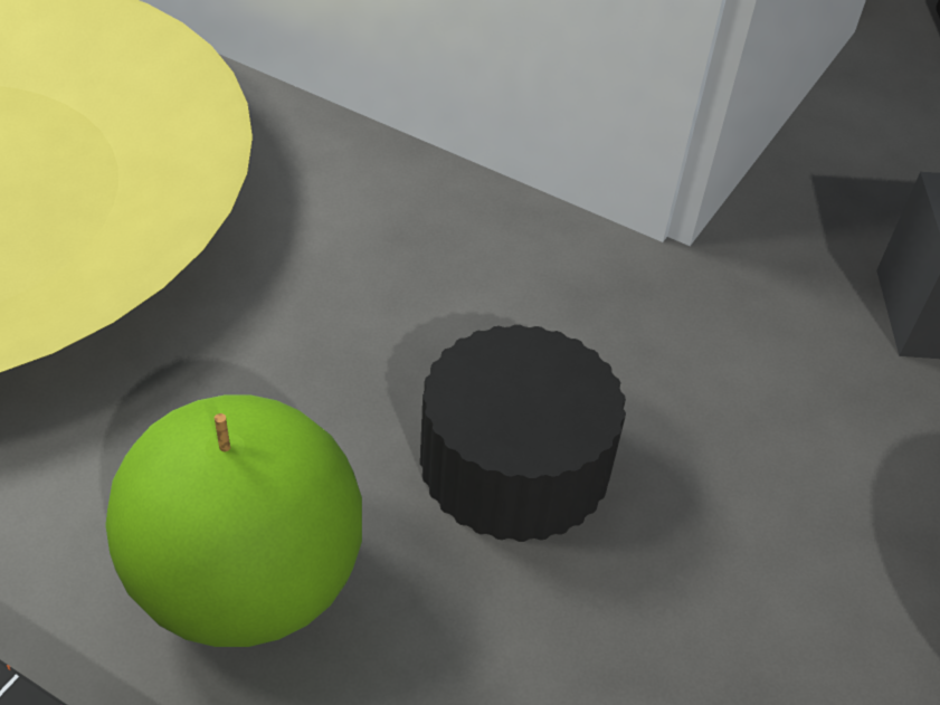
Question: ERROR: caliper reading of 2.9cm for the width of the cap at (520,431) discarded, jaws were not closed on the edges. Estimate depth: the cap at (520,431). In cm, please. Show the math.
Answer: Real span ≈ 5.1 cm
Edge pixels: (422, 422), (619, 443)
Span in pixels = √((619 - 422)² + (443 - 422)²) = 198 px
Focal length ≈ 1170 px
Distance from the camera = focal length · real span / span in pixels = 1170 · 5.1 / 198 = 30.1 cm
